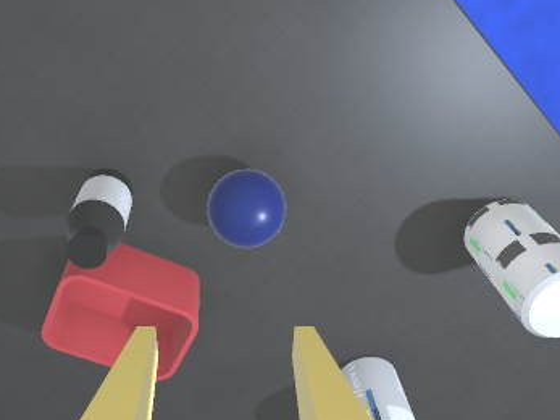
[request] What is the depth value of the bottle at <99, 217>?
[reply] The bottle at <99, 217> sits about 0.413 m away.
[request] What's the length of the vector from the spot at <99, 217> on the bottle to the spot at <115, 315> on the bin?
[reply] Somewhere around 0.173 m.
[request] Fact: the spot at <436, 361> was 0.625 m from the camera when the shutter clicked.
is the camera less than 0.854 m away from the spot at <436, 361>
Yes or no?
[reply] yes
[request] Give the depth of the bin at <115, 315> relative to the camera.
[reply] 0.55 m.
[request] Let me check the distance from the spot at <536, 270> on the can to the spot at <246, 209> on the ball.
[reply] Straight line: 0.226 m.
